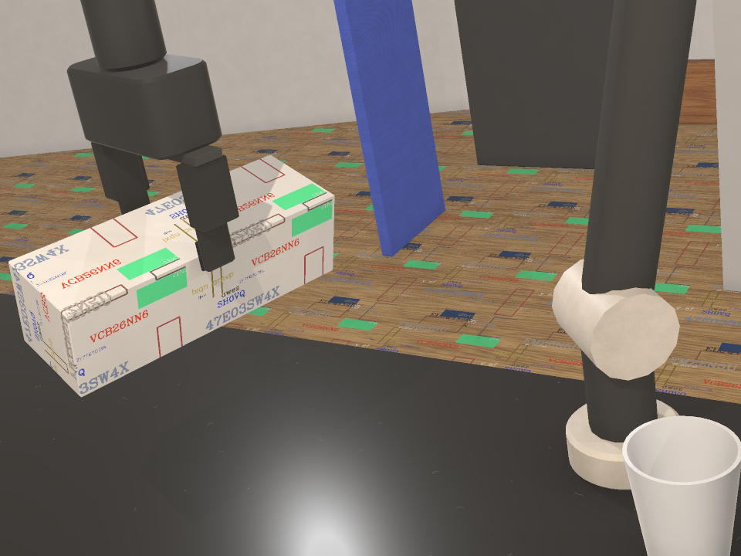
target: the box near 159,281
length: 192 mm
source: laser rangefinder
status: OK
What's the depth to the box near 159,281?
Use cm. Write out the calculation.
True size = 19.2 cm (given)
Edge pixels: (24, 337), (333, 211)
Size in the image = sqrt((333 - 24)**2 + (337 - 211)**2) = 334 px
Focal length ~ 1050 px
Distance from the camera = focal length * true size / size in the image = 1050 * 19.2 / 334 = 60.4 cm
